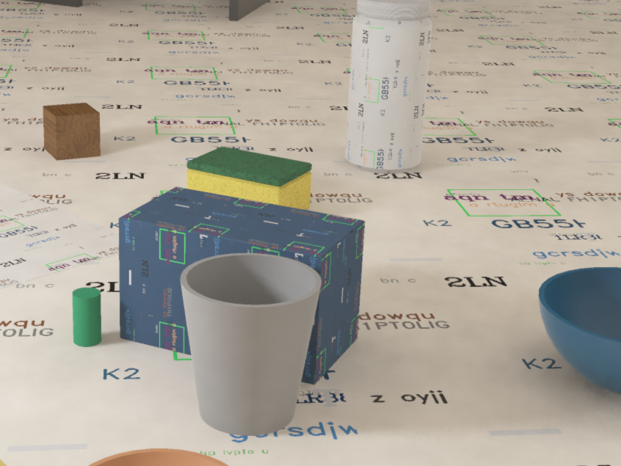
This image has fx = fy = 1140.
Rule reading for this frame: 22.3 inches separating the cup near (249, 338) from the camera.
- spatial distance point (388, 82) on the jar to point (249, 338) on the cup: 19.3 inches
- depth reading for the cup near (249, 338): 22.3 inches
